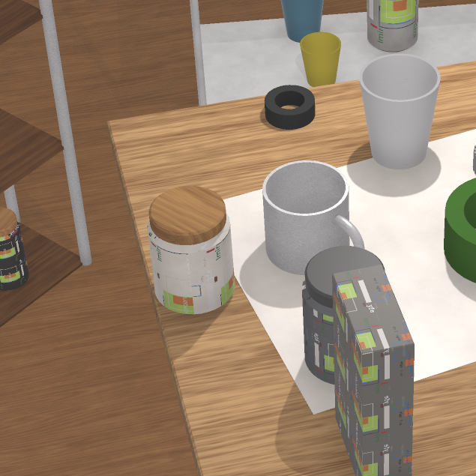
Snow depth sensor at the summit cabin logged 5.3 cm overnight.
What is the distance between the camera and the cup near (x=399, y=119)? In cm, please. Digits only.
168

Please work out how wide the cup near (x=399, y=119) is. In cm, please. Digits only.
7

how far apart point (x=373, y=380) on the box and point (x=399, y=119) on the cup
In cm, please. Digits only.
43

